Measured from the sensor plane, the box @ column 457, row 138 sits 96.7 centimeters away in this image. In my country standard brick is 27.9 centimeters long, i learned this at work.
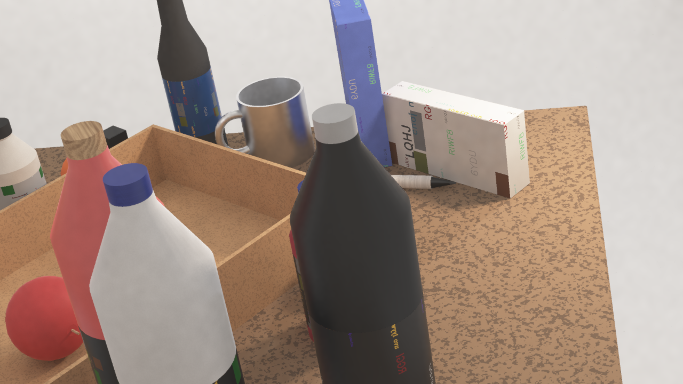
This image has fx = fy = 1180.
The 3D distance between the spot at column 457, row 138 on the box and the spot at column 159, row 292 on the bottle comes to 43.5 centimeters.
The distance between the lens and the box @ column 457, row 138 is 96.7 centimeters.
